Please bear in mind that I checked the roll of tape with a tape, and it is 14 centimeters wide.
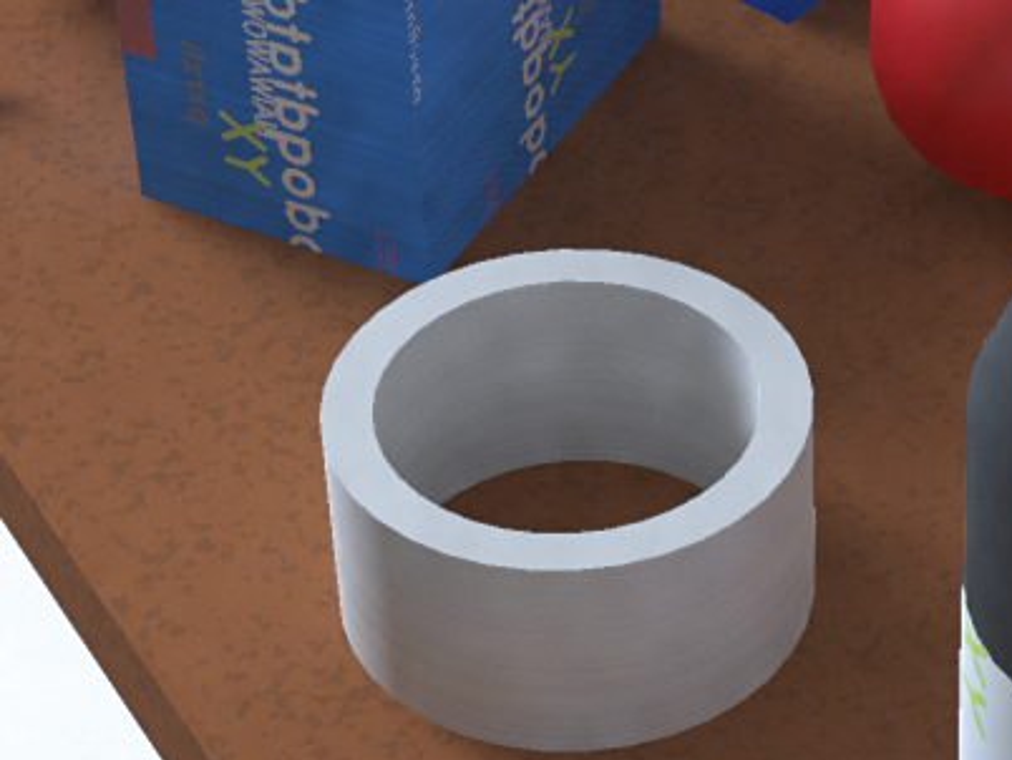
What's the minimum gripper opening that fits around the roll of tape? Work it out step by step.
Actual size = 14.0 cm (as stated)
So the width is 14.0 cm.
